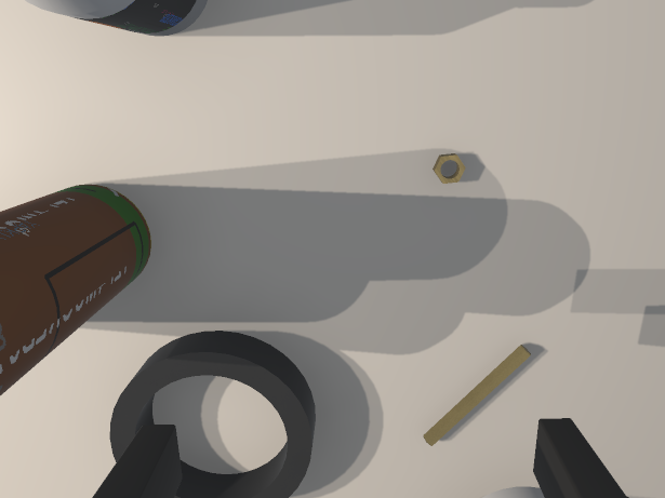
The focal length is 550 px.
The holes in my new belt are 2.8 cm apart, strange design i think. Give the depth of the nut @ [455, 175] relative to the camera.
It's 25.7 cm away.

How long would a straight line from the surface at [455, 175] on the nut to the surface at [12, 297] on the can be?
Estimated: 18.2 cm.

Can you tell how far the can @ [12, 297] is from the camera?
Around 17.1 cm.

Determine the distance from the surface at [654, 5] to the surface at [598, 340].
Approximately 16.4 cm.

